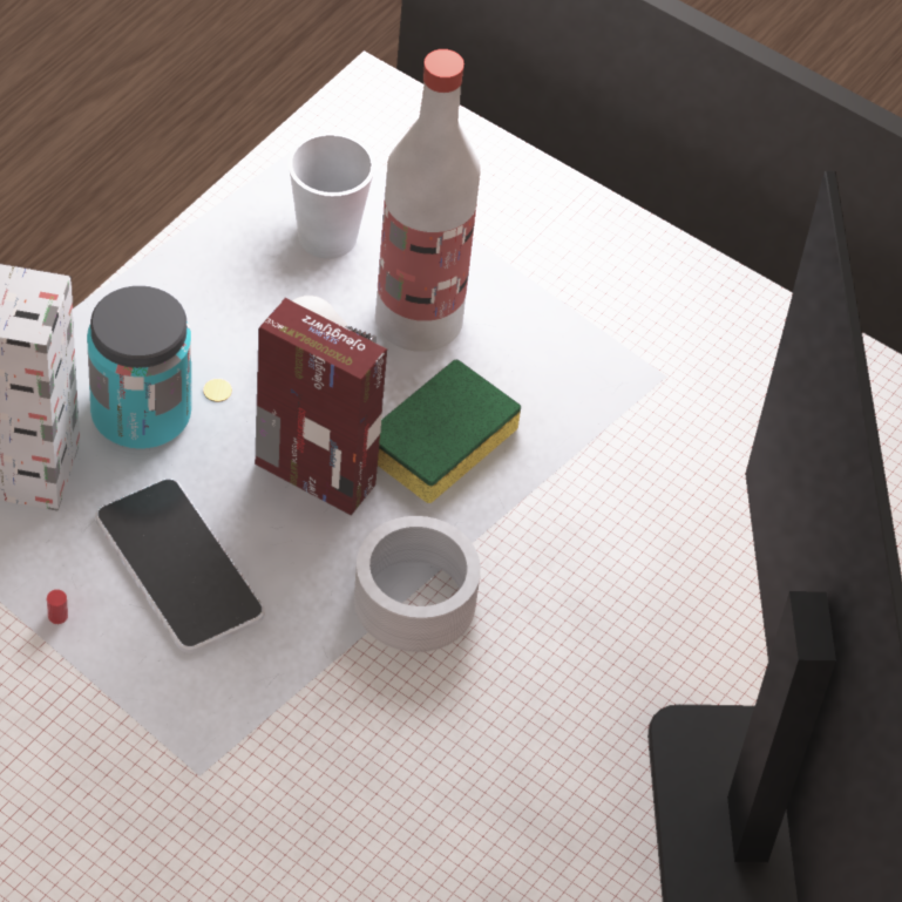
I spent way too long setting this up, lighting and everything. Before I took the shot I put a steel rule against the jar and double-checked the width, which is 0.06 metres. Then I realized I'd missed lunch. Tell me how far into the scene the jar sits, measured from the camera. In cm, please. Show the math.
Actual size ≈ 6.0 cm (as stated)
Endpoints: (88, 366), (190, 366)
Size in pixels = 190 - 88 = 102 px
Focal length ≈ 2710 px
Distance from the camera = focal length · actual size / size in pixels = 2710 · 6.0 / 102 = 159.4 cm
